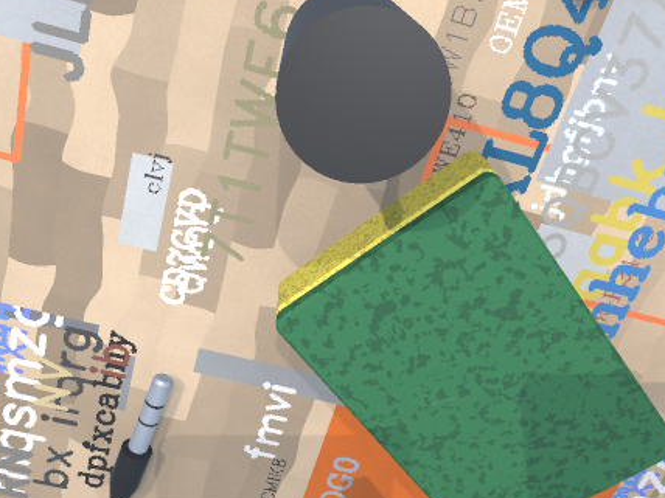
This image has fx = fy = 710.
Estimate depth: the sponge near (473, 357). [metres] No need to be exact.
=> 0.19m or so.
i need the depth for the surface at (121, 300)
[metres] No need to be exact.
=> Roughly 0.21m.
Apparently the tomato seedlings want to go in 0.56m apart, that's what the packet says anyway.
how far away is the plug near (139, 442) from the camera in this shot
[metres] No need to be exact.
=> The plug near (139, 442) sits about 0.22m away.
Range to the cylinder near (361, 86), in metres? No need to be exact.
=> Roughly 0.13m from the viewpoint.
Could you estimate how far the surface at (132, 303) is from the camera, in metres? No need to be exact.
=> It's roughly 0.21m from the lens.
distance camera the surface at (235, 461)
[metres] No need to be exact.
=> 0.24m or so.
